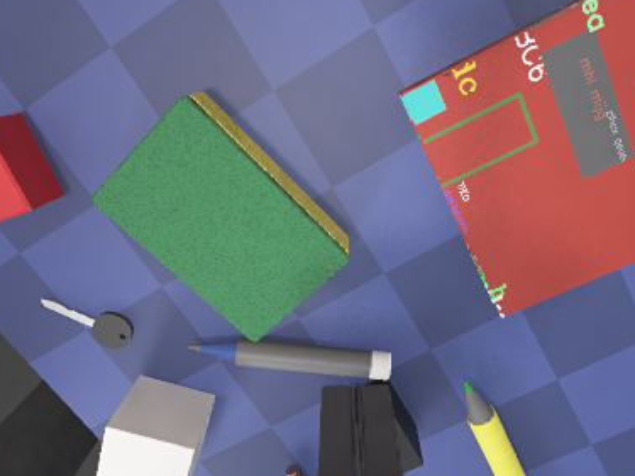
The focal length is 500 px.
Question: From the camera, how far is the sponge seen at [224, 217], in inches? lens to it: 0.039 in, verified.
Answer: That 0.039 in doesn't fit this picture. I'd estimate 10 in.

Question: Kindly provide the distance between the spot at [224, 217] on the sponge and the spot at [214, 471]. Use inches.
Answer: ~7.9 in

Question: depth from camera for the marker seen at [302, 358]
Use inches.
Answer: Roughly 11.7 in from the viewpoint.

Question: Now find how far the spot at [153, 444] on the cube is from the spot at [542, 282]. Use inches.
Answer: It's about 9.2 in.

